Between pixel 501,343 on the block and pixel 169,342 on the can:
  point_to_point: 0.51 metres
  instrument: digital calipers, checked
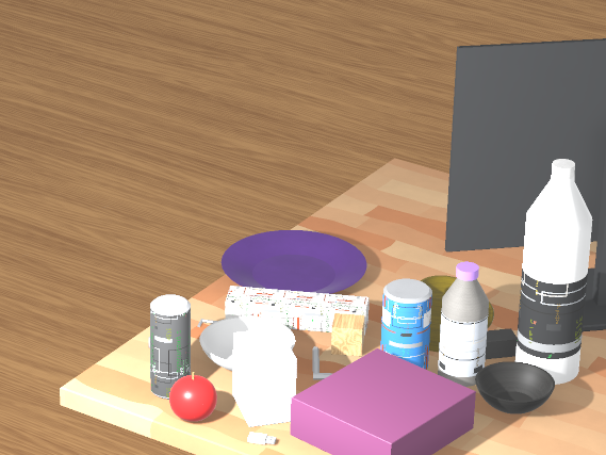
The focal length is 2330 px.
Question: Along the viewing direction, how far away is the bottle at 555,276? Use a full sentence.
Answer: The distance from the camera to the bottle at 555,276 is 3.33 metres.

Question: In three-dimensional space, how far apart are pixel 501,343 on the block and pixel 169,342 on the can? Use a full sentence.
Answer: The straight-line distance between pixel 501,343 on the block and pixel 169,342 on the can is 0.51 metres.

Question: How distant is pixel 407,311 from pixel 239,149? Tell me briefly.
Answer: Going straight from pixel 239,149 to pixel 407,311 covers 2.47 metres.

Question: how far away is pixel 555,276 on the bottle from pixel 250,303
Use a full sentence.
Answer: Measured in 3D, the distance from pixel 555,276 on the bottle to pixel 250,303 is 0.48 metres.

